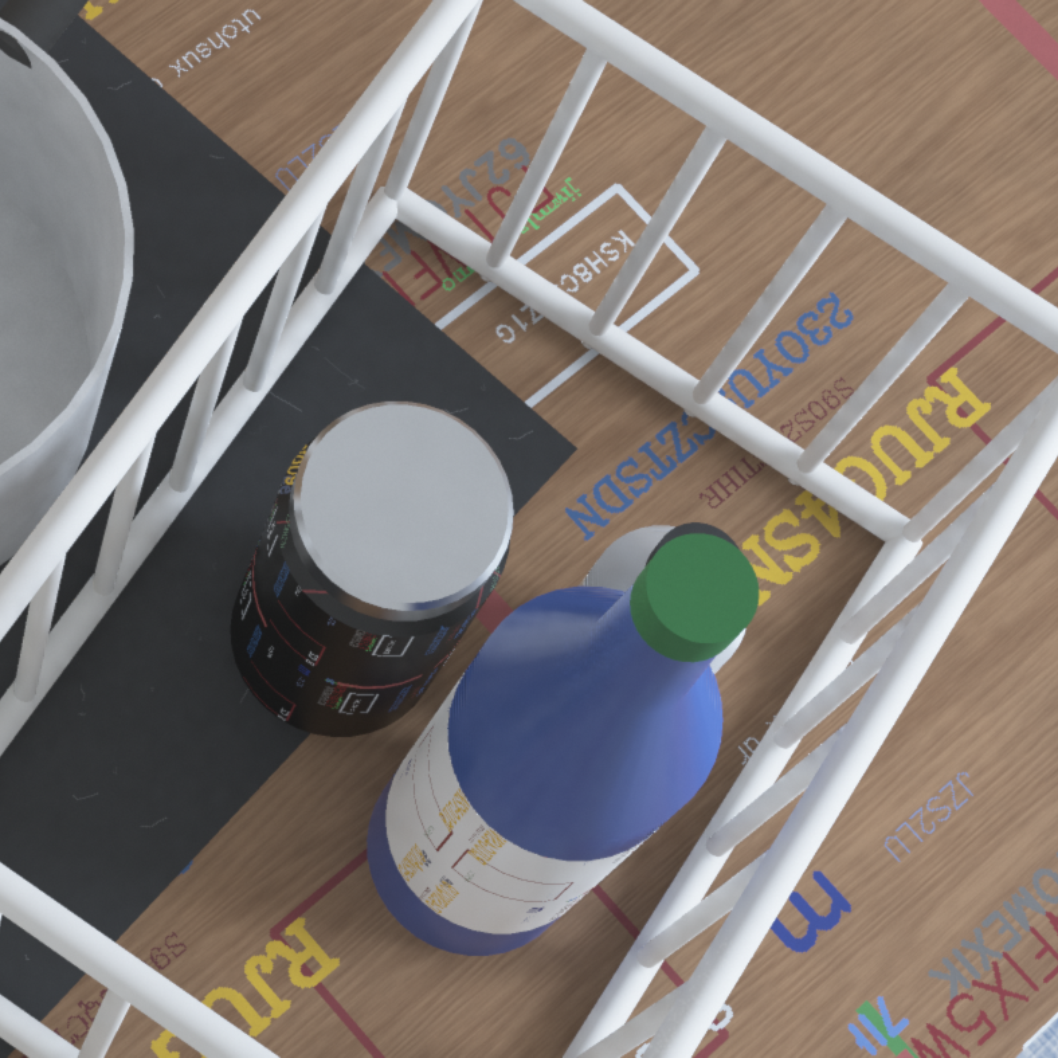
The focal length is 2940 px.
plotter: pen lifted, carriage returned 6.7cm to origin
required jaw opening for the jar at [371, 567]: 7.3cm
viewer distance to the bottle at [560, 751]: 83.7cm
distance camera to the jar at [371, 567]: 91.7cm
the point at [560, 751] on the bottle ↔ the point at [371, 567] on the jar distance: 10.7cm
